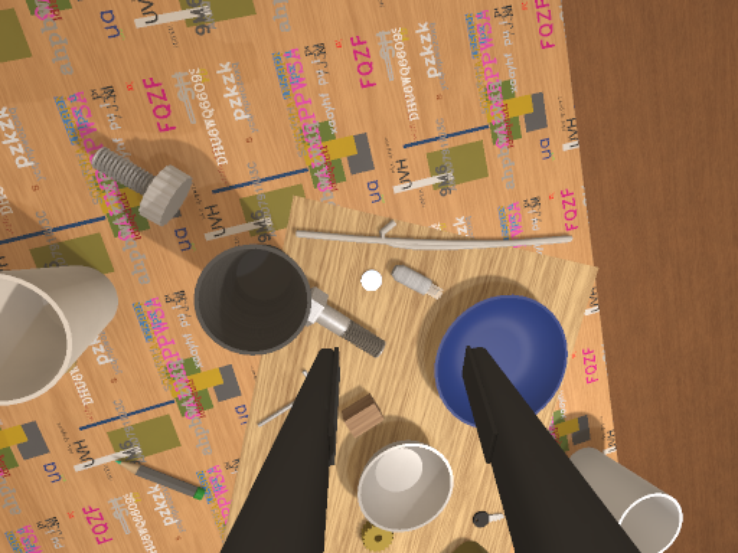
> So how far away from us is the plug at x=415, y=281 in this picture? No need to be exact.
41 centimetres
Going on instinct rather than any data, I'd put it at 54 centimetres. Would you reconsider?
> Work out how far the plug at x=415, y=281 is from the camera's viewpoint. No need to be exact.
41 centimetres
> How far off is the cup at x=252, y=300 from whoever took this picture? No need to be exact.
39 centimetres
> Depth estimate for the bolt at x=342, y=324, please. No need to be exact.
40 centimetres
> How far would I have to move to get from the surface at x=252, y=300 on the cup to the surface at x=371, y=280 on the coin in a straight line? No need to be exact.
11 centimetres
